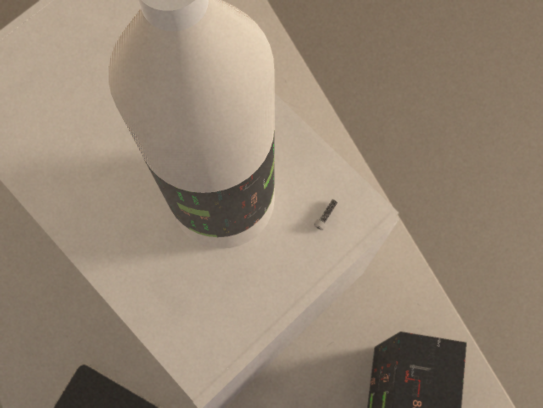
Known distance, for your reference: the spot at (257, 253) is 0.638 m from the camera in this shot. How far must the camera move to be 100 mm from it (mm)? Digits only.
538
